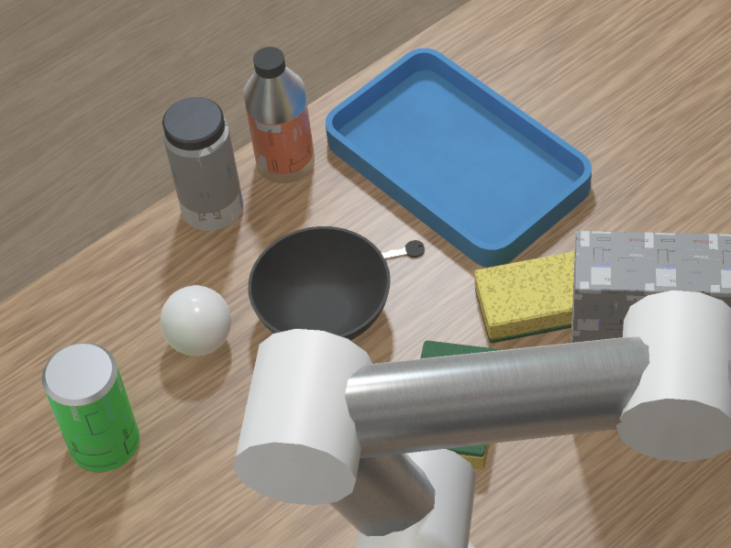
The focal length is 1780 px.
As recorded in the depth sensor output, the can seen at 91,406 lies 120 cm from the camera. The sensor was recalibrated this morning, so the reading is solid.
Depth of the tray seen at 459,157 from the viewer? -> The camera is 142 cm from the tray seen at 459,157.
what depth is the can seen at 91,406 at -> Using the given value, 120 cm.
